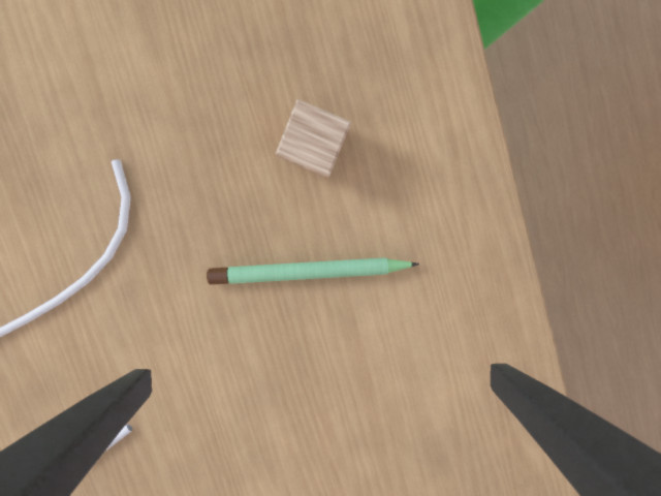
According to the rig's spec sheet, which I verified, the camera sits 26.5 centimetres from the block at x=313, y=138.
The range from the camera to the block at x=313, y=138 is 26.5 centimetres.
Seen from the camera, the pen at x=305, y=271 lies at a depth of 29.4 centimetres.
